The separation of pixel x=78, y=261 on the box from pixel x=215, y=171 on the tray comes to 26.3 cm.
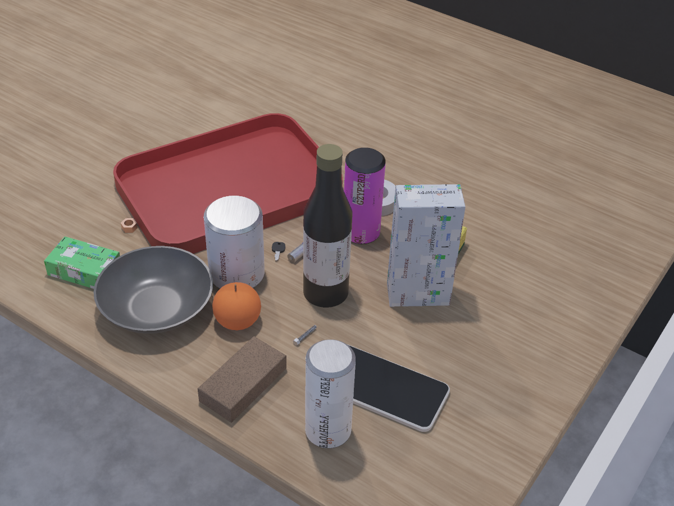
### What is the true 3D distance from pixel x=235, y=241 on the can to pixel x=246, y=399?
19.3 cm

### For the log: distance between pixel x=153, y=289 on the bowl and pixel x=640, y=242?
65 cm

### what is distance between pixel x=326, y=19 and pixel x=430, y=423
87.8 cm

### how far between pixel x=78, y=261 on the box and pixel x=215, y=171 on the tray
26.3 cm

